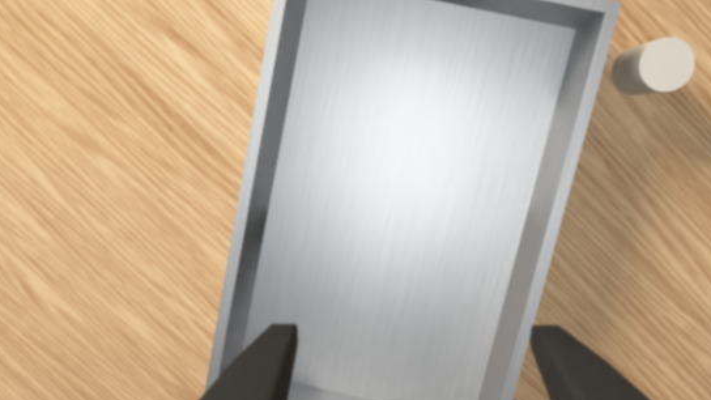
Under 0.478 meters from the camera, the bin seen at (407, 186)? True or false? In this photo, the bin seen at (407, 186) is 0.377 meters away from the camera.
true
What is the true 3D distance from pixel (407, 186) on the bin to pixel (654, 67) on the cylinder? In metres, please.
It comes to 0.175 meters.
